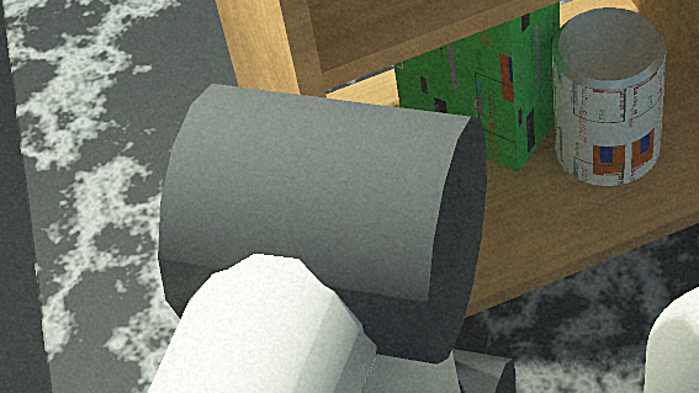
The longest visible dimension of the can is 12.5 cm.
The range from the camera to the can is 98.9 cm.
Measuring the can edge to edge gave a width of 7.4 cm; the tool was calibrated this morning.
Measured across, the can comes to 7.4 cm.
